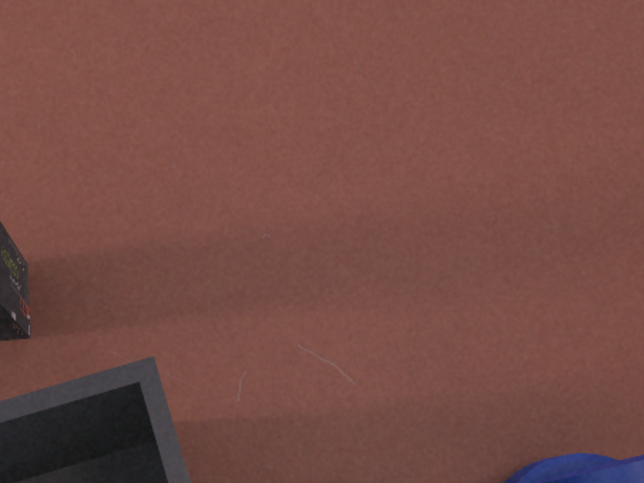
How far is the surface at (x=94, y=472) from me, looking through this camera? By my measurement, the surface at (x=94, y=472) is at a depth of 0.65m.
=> 0.65m
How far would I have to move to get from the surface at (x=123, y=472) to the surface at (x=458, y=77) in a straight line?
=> 0.392m
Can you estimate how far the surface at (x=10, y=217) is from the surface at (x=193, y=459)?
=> 0.223m
